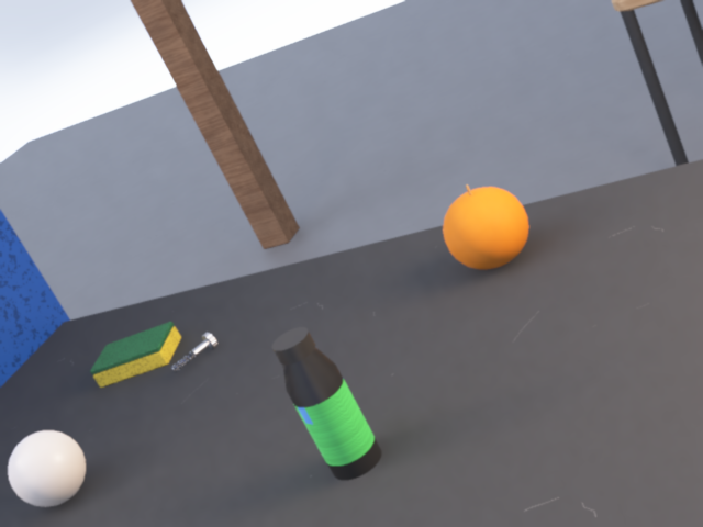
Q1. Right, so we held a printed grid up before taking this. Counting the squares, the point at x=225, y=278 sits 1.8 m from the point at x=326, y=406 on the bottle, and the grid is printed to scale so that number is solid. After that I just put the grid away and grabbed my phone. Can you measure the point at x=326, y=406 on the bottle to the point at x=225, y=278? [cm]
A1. 180 centimetres

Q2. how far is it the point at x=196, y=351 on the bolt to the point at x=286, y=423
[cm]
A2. roughly 16.8 centimetres

